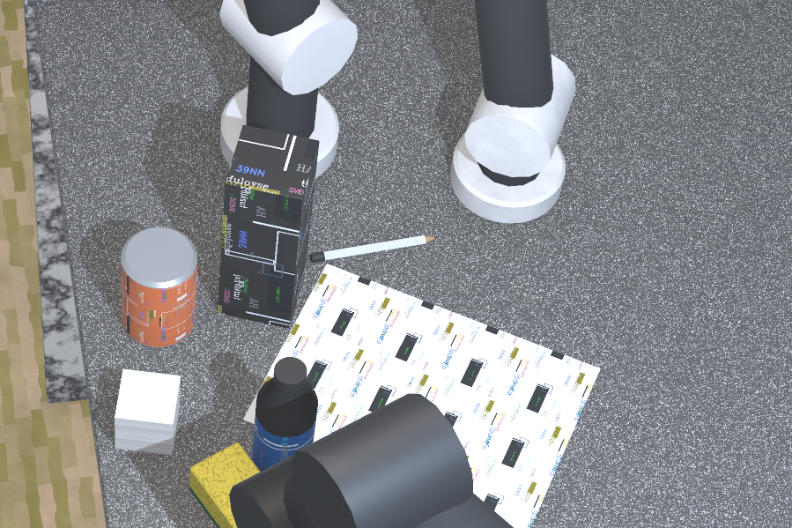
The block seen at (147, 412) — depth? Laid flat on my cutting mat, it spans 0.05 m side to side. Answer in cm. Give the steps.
Actual size: about 5.0 cm (given)
Opposite edges: (116, 408), (177, 415)
Apparent size = sqrt((177 - 116)^2 + (415 - 408)^2) = 61 px
Focal length: about 2260 px
Depth = focal length * actual size / apparent size = 2260 * 5.0 / 61 = 185.2 cm
